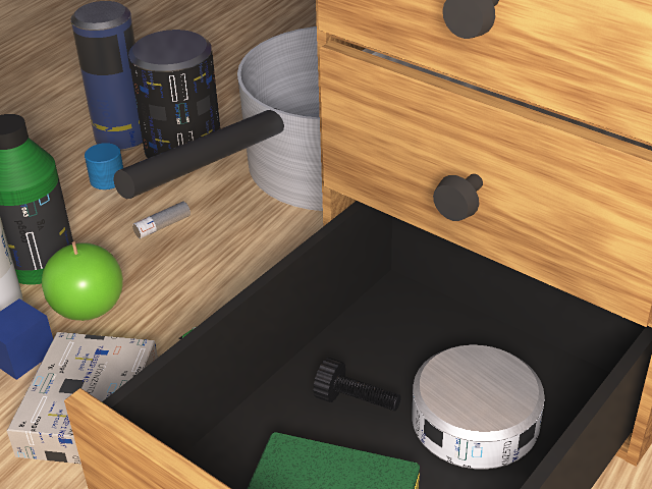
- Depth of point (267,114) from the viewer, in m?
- 0.83 metres
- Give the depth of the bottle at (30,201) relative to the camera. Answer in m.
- 0.77 metres
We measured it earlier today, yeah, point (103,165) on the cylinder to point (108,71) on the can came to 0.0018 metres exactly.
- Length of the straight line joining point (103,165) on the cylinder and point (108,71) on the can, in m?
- About 0.09 metres, going by the photo. Is 0.0018 metres a typo?
